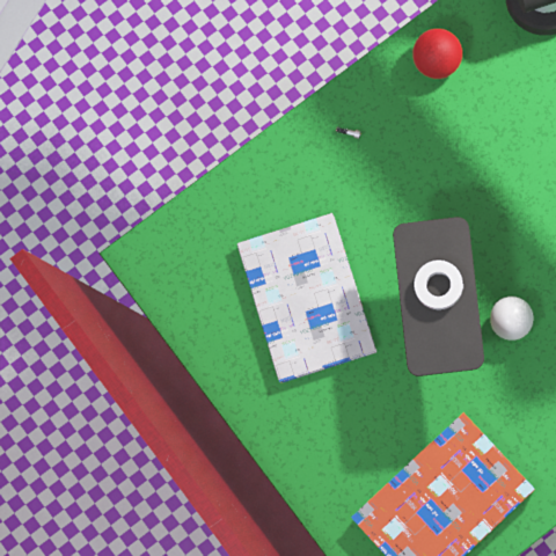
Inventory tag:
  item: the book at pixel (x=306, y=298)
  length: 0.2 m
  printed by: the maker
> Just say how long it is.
0.2 m.
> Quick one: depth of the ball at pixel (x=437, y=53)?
2.15 m.
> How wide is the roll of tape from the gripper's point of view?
0.06 m.
